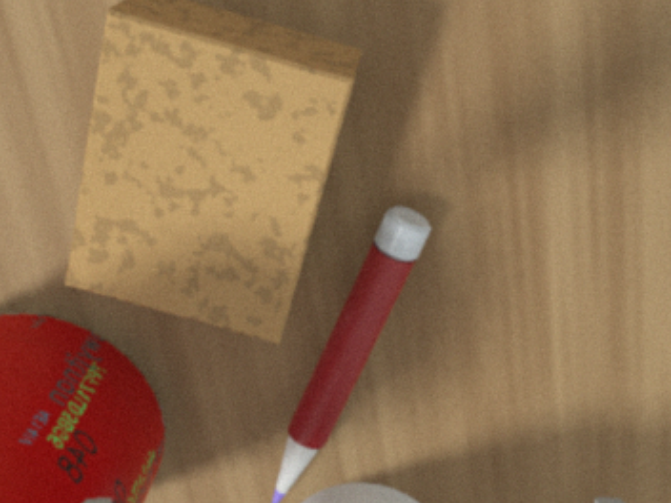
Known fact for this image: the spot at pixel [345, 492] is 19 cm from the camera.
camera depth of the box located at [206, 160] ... 14.2 cm
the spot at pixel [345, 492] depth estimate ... 19 cm
